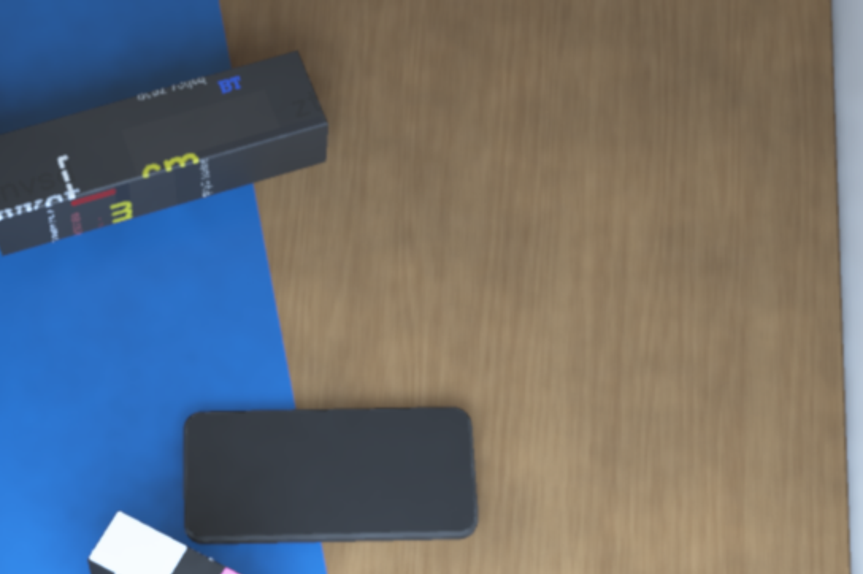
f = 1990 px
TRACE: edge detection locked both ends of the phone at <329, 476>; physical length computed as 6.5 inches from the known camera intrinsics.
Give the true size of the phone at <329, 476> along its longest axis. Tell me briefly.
Along its longest axis, the phone at <329, 476> measures 6.5 inches.
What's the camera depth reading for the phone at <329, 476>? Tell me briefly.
The phone at <329, 476> sits 44.5 inches from the camera.
